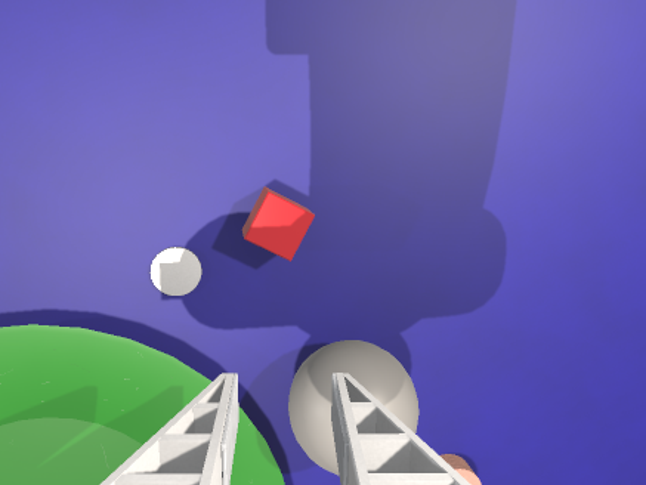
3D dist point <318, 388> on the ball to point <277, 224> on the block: 6.9 cm.
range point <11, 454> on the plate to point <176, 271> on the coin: 11.5 cm.
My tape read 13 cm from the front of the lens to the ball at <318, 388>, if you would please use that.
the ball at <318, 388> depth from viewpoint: 13 cm.
